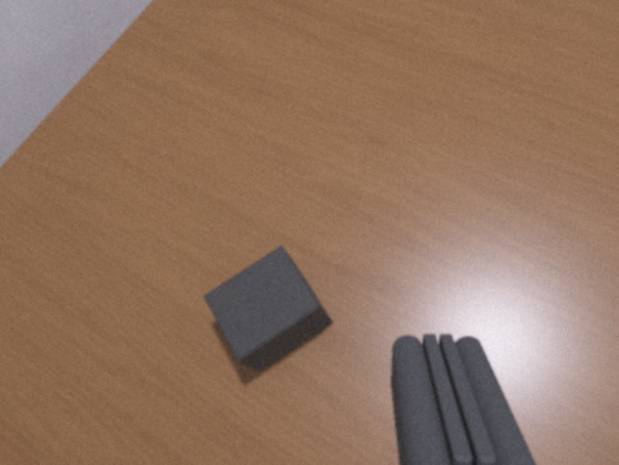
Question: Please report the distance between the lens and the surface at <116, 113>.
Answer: 47.2 cm, roughly.

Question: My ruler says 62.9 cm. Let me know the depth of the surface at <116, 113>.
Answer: The depth is 62.9 cm.

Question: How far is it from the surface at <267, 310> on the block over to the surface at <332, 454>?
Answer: Straight line: 12.9 cm.

